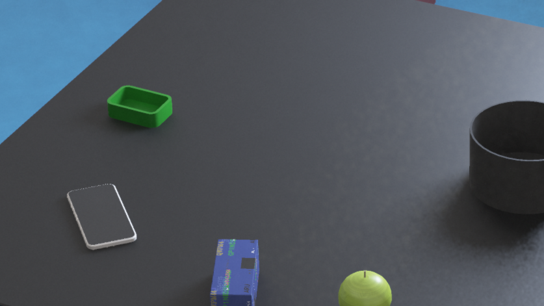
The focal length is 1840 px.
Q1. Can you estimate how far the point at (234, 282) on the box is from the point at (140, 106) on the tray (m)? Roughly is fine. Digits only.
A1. 0.6

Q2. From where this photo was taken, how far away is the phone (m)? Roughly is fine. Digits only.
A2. 2.7

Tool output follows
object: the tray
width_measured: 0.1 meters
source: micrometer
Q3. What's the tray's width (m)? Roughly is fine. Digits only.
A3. 0.1

